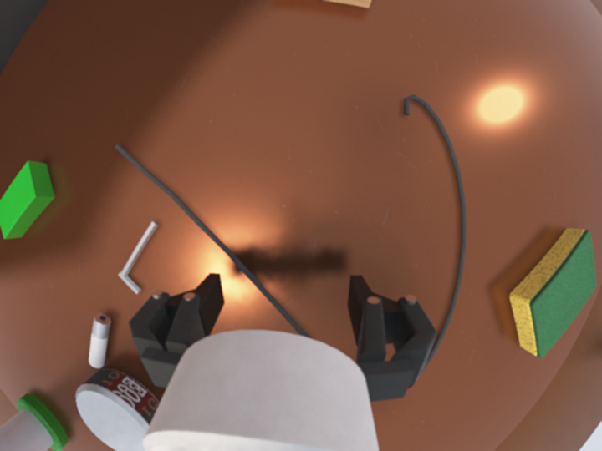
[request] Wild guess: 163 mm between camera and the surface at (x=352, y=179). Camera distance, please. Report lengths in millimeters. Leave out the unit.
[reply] 164
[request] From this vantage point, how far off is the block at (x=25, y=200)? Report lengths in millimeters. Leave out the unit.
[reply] 133
